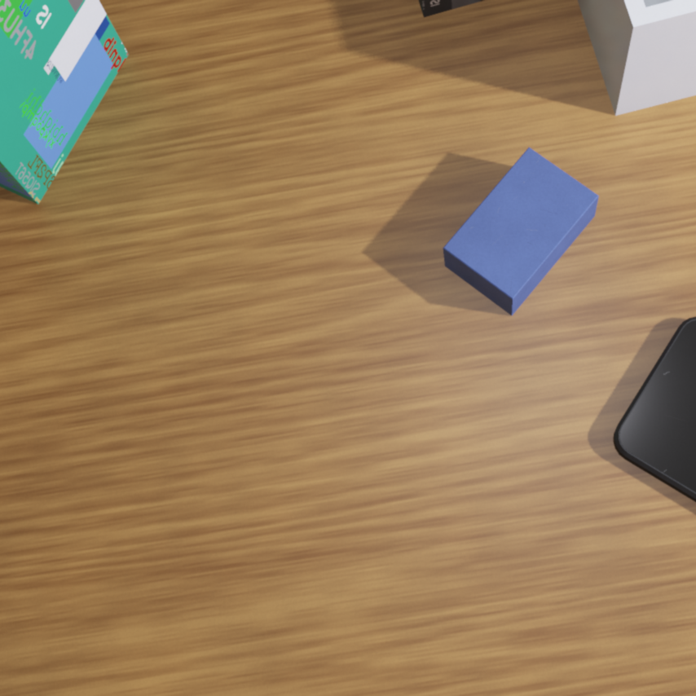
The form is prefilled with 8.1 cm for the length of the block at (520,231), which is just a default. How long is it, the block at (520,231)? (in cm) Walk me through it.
Distance from the camera ~ 52.6 cm
Edge pixels: (473, 286), (566, 174)
Apparent span = sqrt((566 - 473)**2 + (286 - 174)**2) = 146 px
Focal length ~ 1240 px
Actual span = distance from the camera * apparent span / focal length = 52.6 * 146 / 1240 = 6.2 cm
